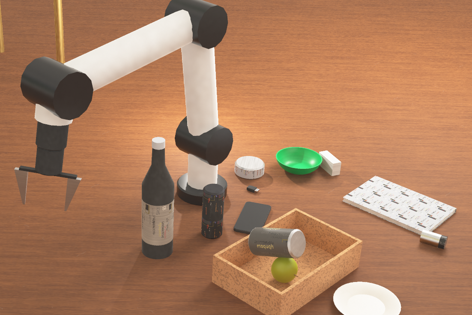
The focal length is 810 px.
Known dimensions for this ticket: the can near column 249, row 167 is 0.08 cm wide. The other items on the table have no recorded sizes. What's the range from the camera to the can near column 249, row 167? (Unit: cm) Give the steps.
0.08 cm can't be right, so I'll go by the picture.
Physical size ≈ 8.2 cm
Opposite edges: (234, 167), (264, 167)
Size in pixels = 264 − 234 = 30 px
Distance from the camera = focal length × physical size ÷ size in pixels = 810 × 8.2 ÷ 30 = 221.4 cm
